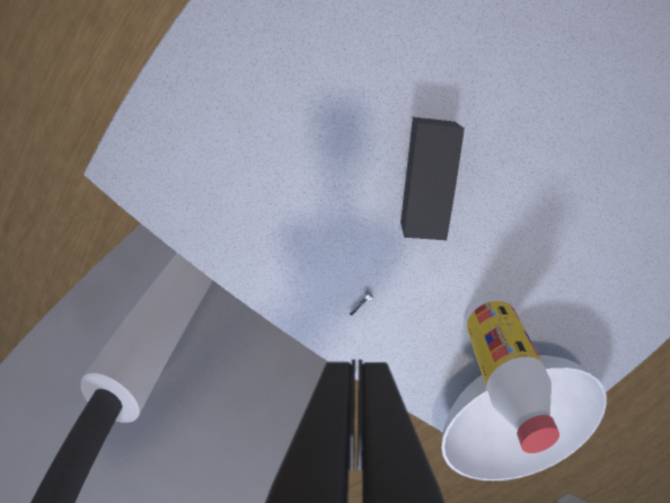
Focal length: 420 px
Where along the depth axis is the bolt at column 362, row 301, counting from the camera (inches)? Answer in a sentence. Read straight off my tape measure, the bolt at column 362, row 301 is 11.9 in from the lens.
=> The bolt at column 362, row 301 sits 11.9 in from the camera.
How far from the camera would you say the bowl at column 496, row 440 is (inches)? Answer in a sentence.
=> The z-distance from the camera to the bowl at column 496, row 440 is 14 in.
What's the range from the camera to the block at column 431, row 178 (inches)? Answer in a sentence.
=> The block at column 431, row 178 is at a depth of 9.4 in.
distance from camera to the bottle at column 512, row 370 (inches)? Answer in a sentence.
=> The z-distance from the camera to the bottle at column 512, row 370 is 8.9 in.
